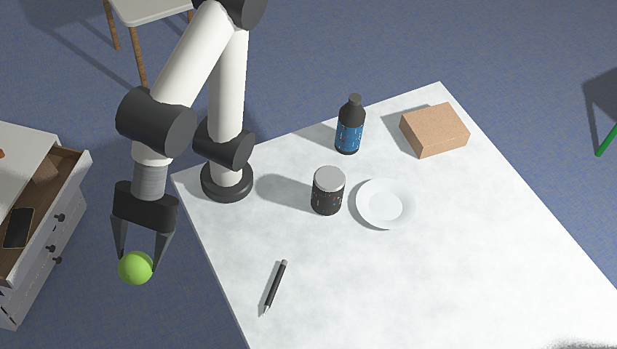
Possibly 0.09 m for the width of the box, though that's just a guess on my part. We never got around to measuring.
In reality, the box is 0.15 m wide.
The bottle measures 0.06 m across.
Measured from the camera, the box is 1.56 m away.
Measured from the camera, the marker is 1.32 m away.
